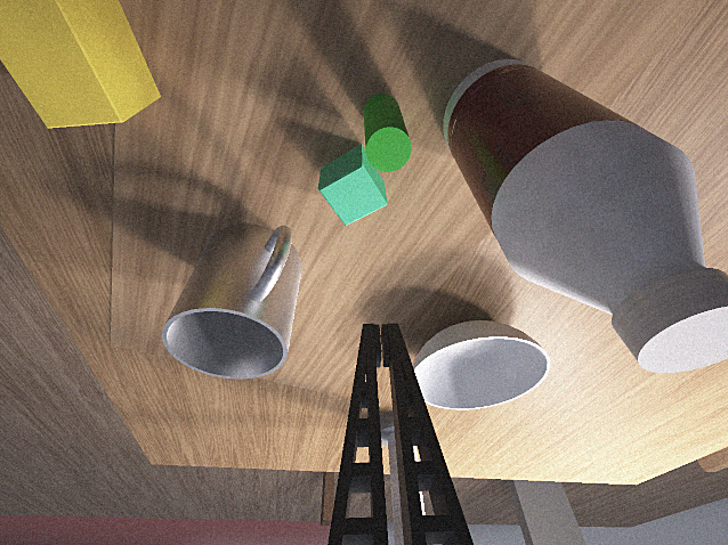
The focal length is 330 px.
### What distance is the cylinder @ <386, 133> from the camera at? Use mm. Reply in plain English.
Depth: 167 mm.

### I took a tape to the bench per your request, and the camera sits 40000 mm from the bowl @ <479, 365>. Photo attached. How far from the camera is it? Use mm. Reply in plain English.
That 40000 mm doesn't fit this picture. I'd estimate 407 mm.

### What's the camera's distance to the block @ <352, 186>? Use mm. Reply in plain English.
214 mm, roughly.

